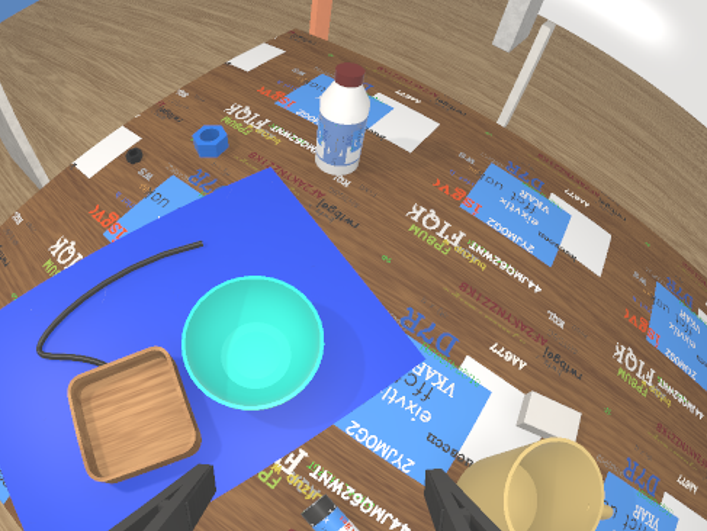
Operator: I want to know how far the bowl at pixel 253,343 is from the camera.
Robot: about 35.6 cm
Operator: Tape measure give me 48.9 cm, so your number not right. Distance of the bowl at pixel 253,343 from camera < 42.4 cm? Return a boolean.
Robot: false
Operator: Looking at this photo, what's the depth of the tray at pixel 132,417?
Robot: about 41.8 cm
